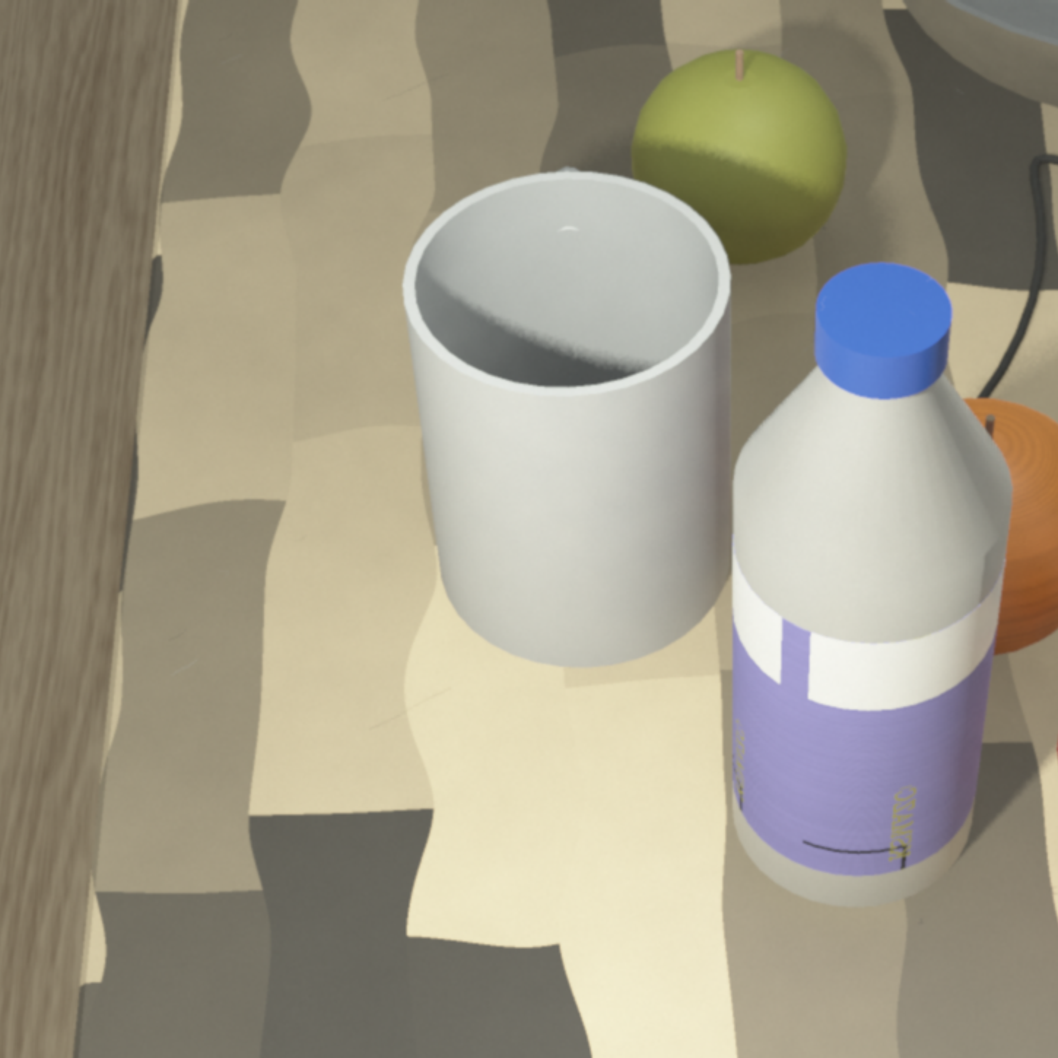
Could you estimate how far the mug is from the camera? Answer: 67.8 cm.
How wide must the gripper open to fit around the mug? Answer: 8.3 cm.
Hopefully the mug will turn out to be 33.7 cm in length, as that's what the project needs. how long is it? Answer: 14 cm.
